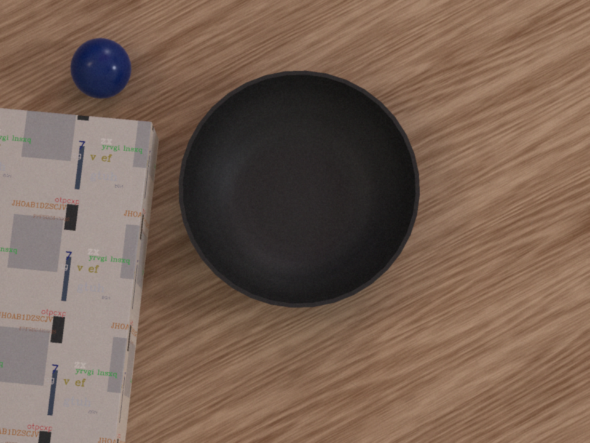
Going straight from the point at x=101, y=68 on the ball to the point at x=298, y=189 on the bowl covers 16.7 cm.
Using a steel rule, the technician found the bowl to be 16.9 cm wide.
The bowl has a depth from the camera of 116.1 cm.
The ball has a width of 4.3 cm.
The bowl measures 16.9 cm across.
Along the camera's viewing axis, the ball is 113.7 cm out.
